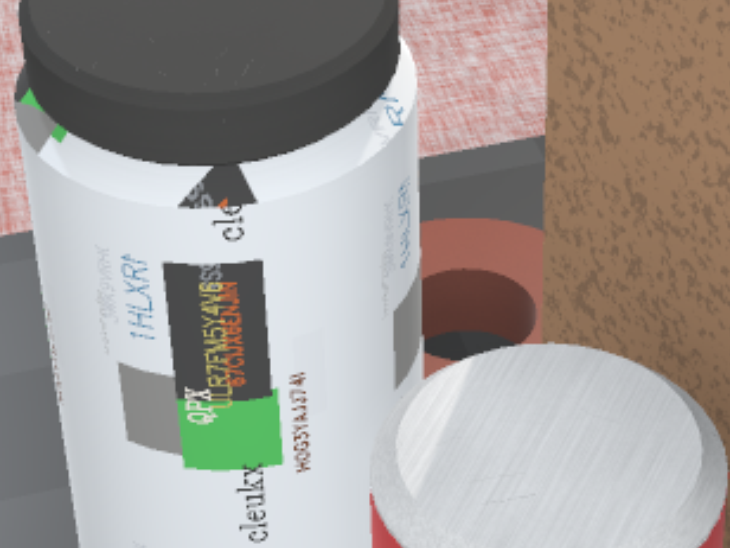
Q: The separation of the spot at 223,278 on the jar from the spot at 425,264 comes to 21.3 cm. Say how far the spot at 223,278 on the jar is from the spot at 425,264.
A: 21.3 cm
